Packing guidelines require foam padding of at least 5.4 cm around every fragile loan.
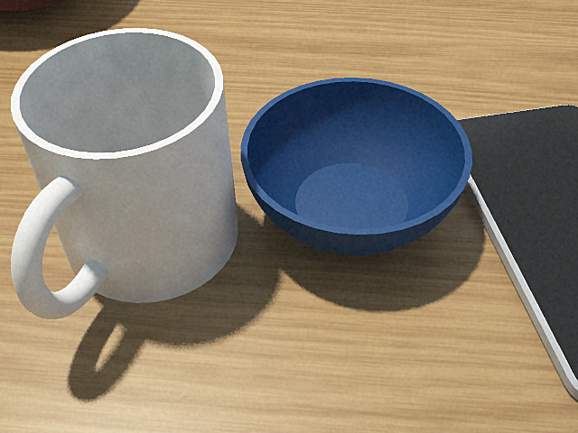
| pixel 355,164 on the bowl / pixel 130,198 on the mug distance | 13 cm |
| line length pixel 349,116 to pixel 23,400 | 19 cm |
